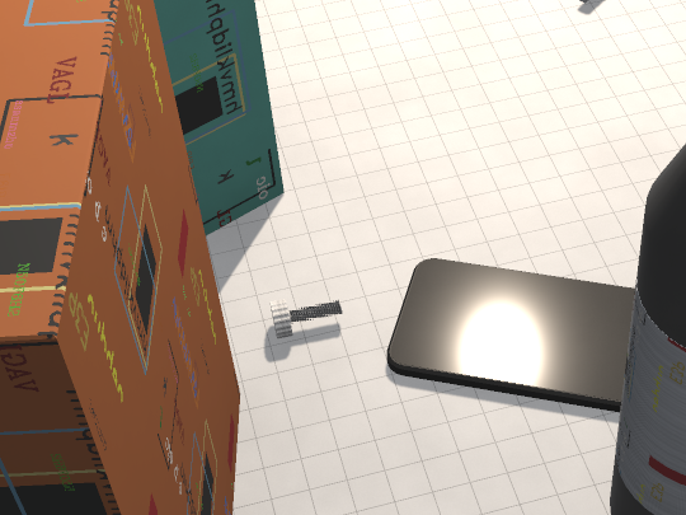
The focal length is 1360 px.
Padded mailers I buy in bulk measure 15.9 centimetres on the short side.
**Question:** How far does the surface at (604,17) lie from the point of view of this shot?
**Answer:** I'd say 85.8 centimetres.

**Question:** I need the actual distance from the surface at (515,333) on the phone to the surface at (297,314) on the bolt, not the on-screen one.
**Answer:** Looks like 11 centimetres.

